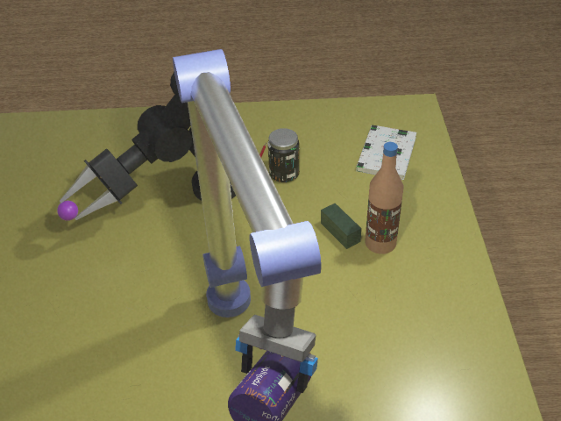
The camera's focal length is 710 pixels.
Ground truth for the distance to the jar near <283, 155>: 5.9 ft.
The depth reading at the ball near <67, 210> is 5.3 ft.
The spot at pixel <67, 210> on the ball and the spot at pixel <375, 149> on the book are 2.7 ft apart.
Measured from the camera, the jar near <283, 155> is 5.9 ft away.
